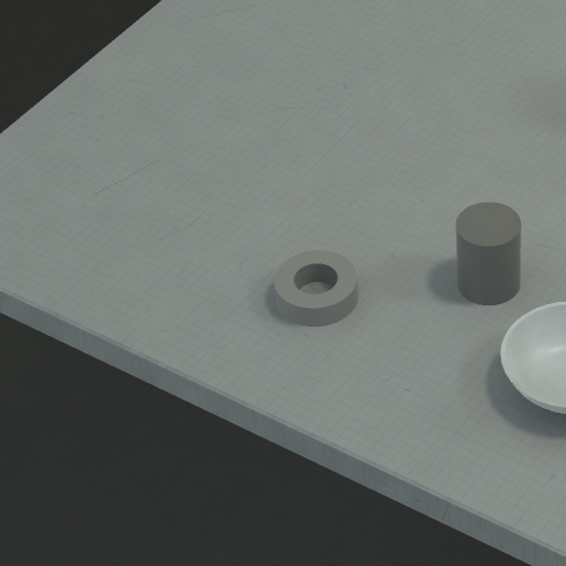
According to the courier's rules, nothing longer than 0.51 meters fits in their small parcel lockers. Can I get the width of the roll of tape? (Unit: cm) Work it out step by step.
Distance from the camera ≈ 137.0 cm
Opposite edges: (275, 288), (357, 288)
Size in pixels = 357 - 275 = 82 px
Focal length ≈ 1890 px
True size = distance from the camera × size in pixels / focal length = 137.0 × 82 / 1890 = 5.9 cm
